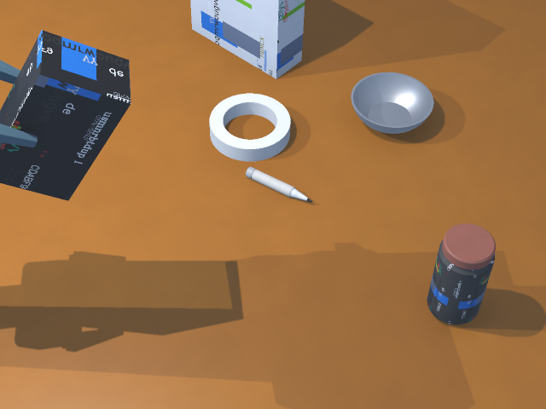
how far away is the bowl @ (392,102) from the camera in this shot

139 centimetres

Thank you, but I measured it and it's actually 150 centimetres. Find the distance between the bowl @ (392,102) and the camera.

150 centimetres

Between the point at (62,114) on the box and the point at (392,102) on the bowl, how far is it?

65.2 centimetres

